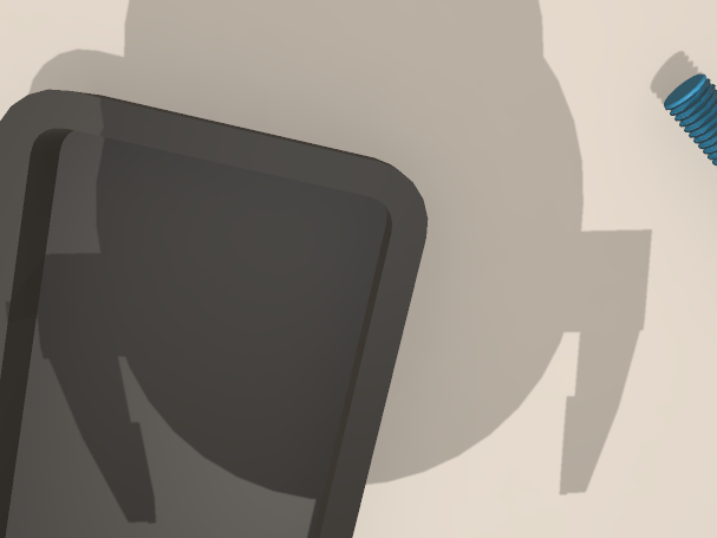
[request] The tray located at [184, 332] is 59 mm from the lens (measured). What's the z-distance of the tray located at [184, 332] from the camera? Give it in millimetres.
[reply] 59
